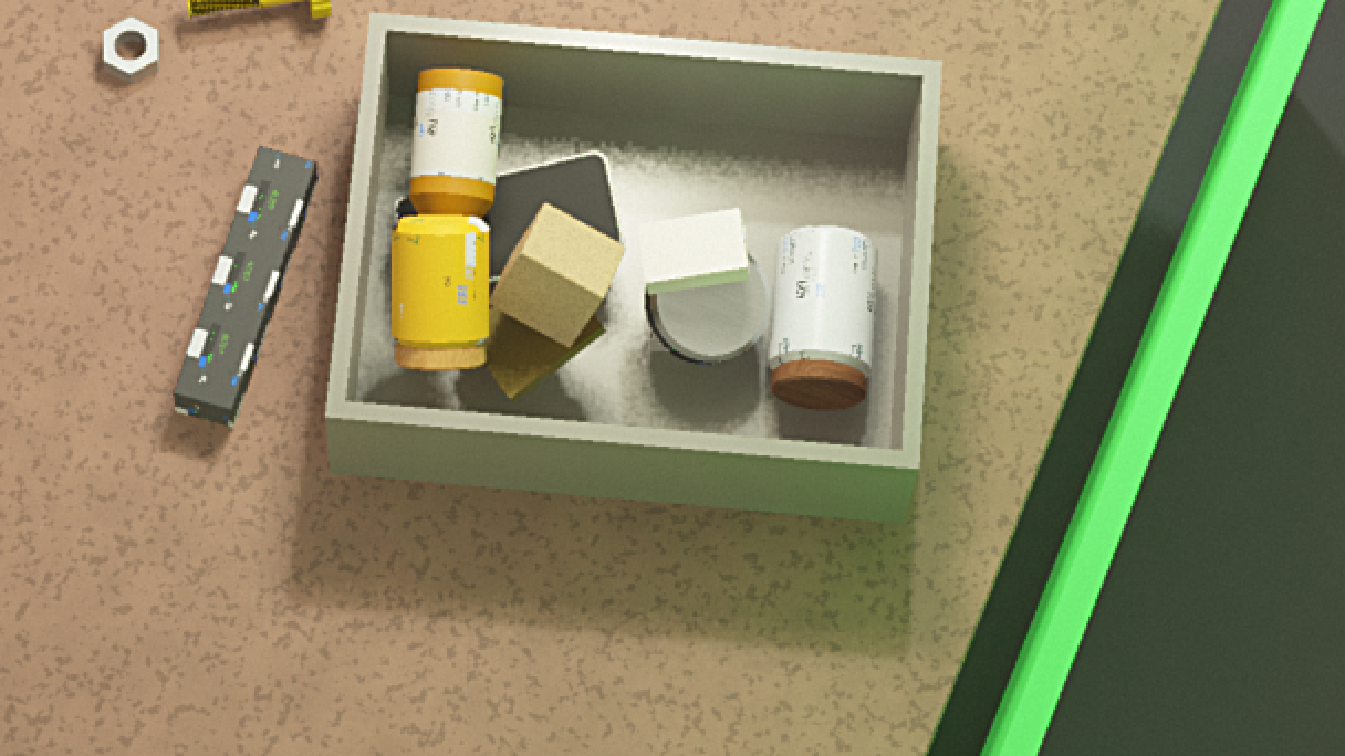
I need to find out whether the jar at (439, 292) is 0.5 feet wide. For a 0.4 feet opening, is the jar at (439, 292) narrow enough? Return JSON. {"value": true}
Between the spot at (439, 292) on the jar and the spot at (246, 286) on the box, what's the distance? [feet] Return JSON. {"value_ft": 0.6}
